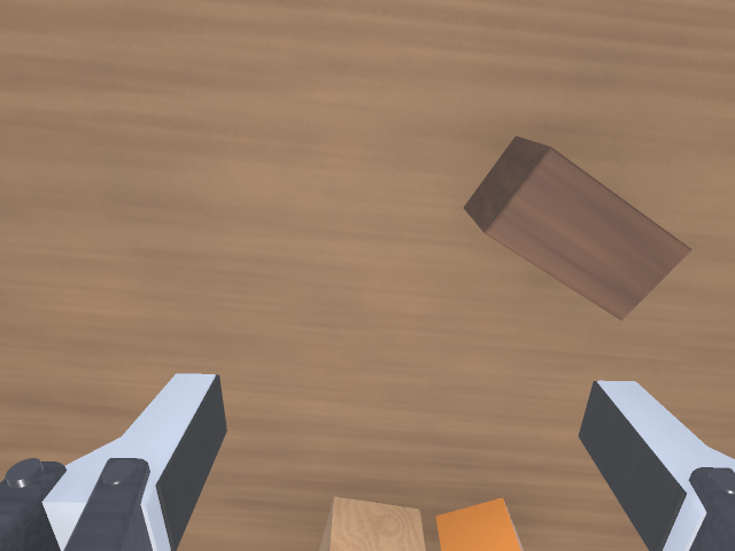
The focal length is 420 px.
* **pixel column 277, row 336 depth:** 0.157 m
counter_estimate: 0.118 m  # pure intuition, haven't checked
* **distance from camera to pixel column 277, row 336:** 0.157 m
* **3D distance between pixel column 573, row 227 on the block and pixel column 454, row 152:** 0.042 m
